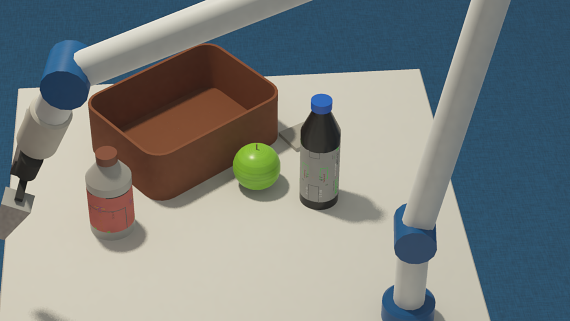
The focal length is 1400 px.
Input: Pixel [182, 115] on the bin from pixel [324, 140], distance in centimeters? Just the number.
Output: 32
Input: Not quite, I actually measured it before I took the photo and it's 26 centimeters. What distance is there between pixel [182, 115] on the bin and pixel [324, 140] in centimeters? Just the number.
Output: 26
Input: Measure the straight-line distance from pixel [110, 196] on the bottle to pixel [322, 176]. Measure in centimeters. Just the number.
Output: 24
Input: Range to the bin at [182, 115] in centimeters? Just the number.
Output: 174
